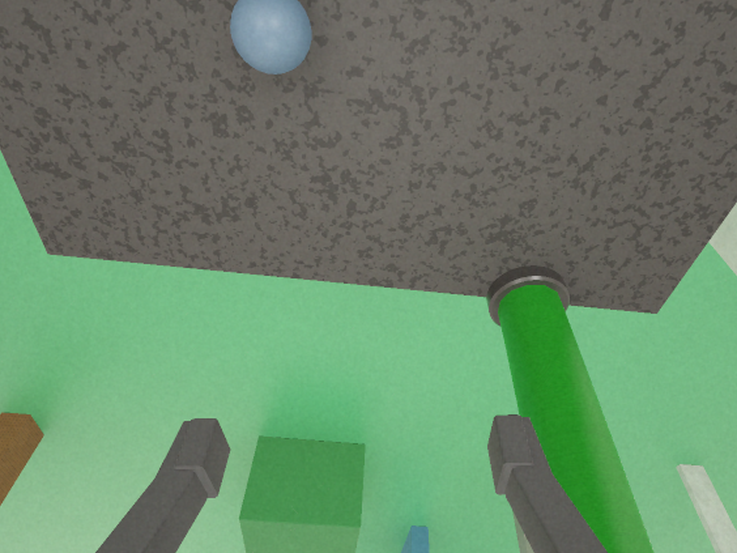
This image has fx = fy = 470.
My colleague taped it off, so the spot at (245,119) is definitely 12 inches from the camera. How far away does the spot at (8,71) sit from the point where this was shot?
11 inches
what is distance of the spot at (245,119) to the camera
12 inches
